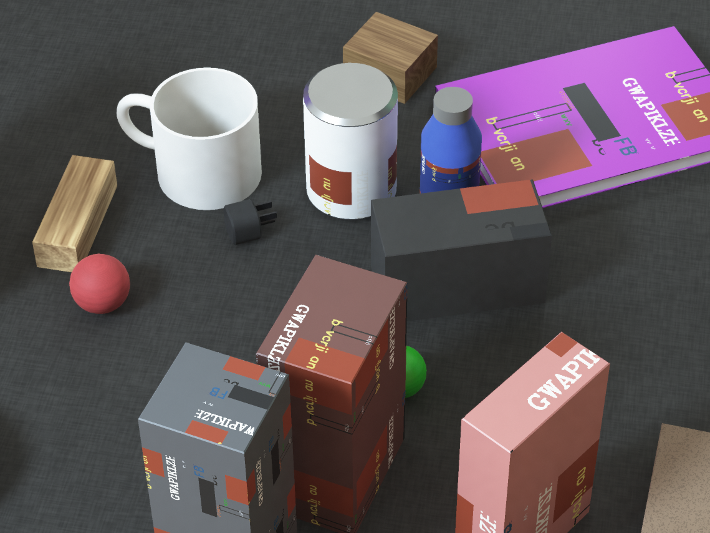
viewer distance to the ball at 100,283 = 141.1cm
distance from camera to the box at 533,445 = 116.7cm
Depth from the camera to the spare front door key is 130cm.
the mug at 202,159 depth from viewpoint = 148cm
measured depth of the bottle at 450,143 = 143.3cm
